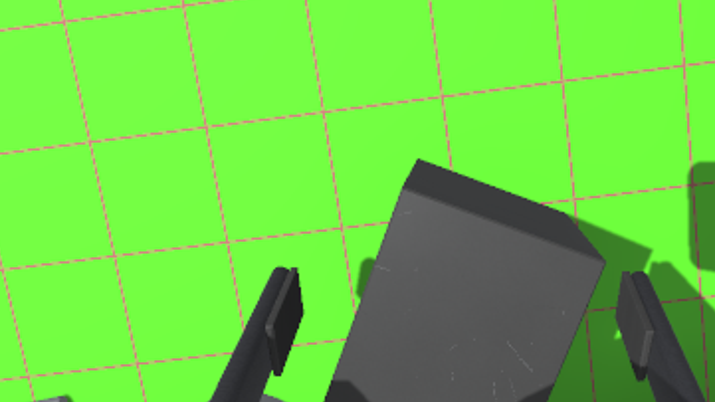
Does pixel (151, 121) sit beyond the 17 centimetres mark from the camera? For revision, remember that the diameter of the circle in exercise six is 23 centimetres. yes
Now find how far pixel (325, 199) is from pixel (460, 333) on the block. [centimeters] 7 centimetres
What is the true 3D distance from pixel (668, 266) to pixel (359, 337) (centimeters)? 11 centimetres
